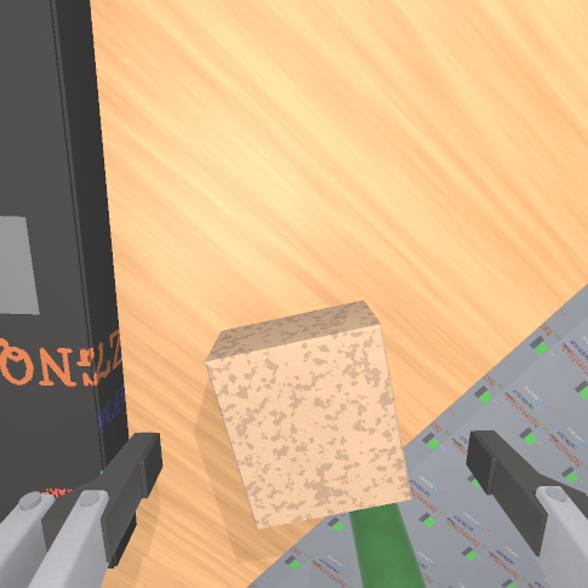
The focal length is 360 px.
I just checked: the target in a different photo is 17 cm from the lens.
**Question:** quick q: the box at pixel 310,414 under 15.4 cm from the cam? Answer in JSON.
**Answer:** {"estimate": true}

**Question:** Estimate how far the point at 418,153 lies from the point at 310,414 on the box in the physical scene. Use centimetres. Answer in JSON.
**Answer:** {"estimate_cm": 9.8}

